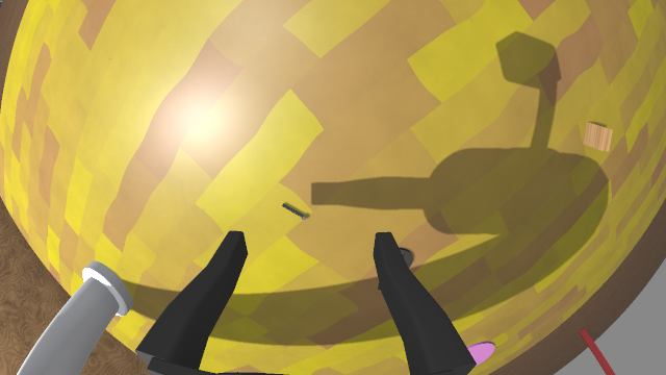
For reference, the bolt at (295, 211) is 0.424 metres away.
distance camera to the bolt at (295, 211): 0.424 metres
